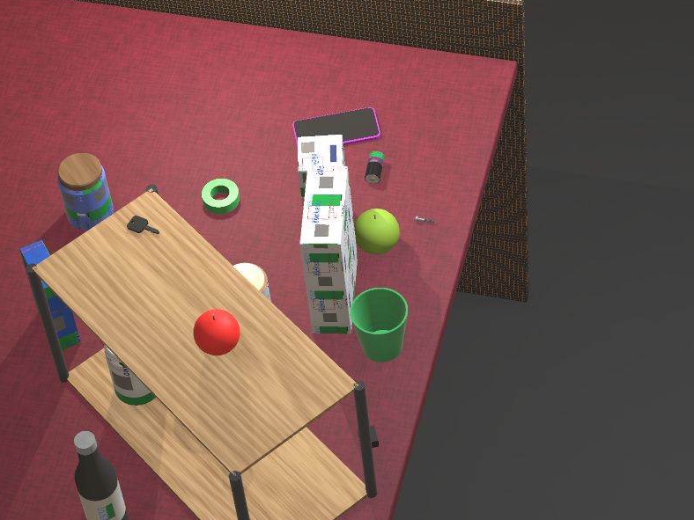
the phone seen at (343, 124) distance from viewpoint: 3.88 m
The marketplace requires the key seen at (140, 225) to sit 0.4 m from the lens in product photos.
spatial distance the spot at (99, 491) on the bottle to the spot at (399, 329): 0.53 m
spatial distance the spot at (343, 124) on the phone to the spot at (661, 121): 1.09 m
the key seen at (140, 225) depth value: 3.41 m
